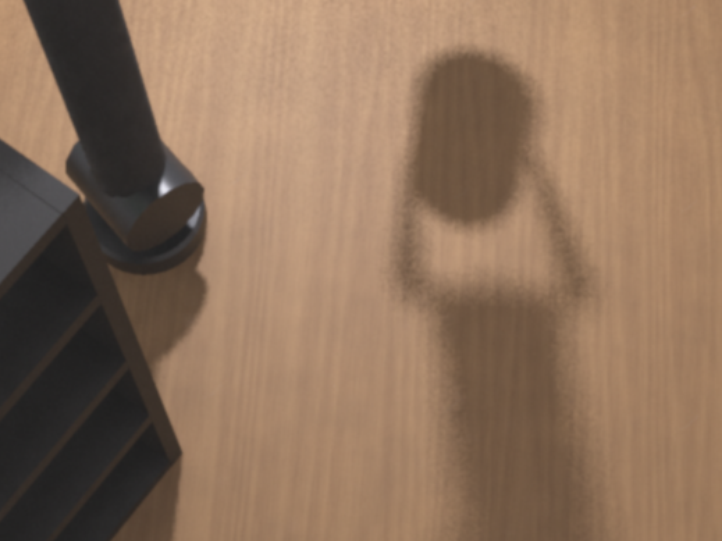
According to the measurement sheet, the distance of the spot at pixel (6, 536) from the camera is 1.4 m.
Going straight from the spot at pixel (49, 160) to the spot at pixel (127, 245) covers 0.19 m.
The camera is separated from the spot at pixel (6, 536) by 1.4 m.
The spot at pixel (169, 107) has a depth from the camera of 1.72 m.
